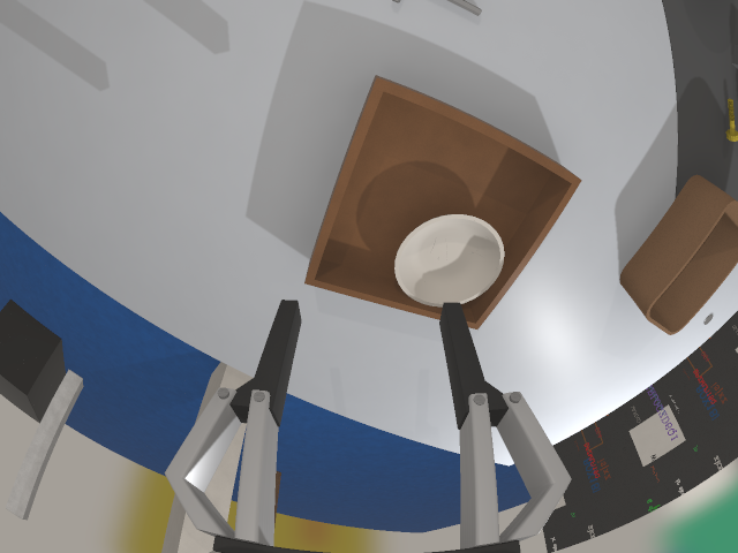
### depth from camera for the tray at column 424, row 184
21 centimetres

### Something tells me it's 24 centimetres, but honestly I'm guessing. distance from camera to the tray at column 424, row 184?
21 centimetres

